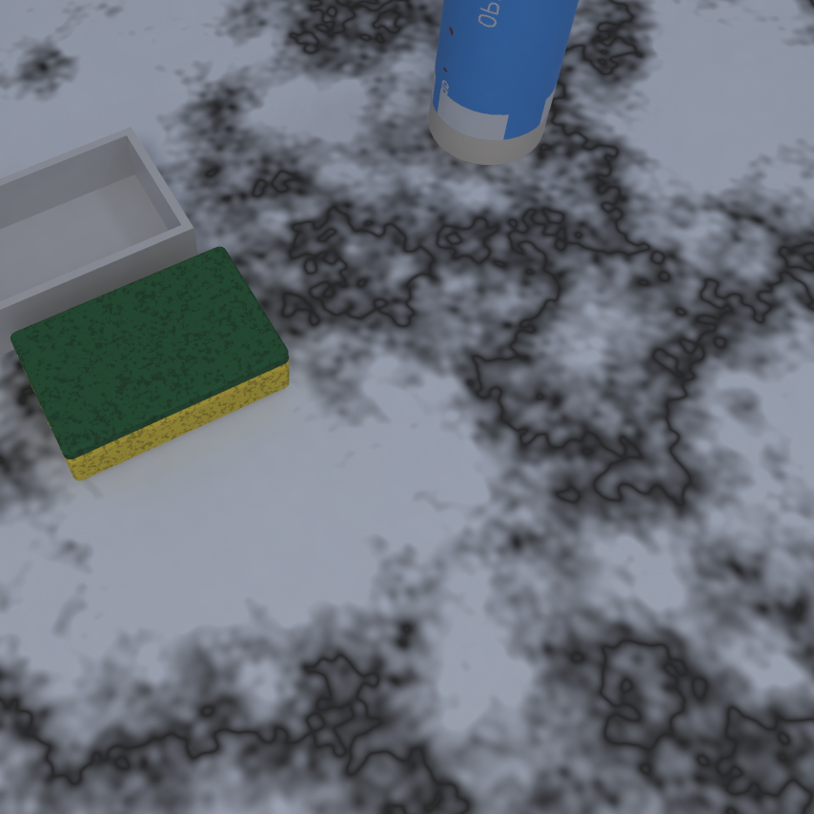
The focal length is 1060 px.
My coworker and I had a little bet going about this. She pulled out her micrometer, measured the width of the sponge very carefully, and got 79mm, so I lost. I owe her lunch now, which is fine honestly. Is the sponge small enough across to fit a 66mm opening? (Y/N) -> N
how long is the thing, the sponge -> roughly 115mm
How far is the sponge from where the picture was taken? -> roughly 497mm
